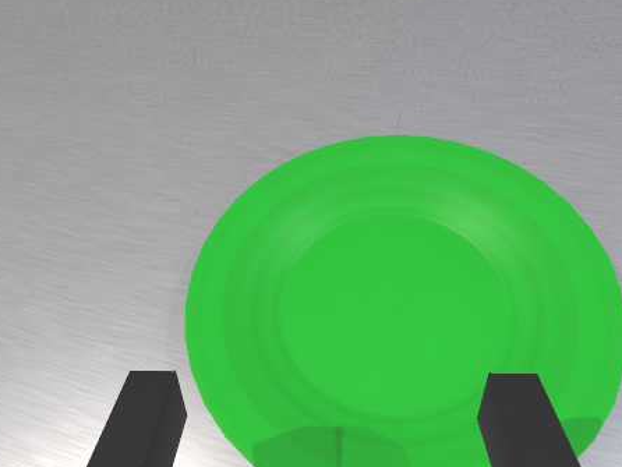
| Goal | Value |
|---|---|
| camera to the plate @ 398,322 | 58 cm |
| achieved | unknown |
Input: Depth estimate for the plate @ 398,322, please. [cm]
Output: About 20.7 cm.
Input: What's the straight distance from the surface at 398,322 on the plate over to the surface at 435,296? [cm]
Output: About 2.1 cm.
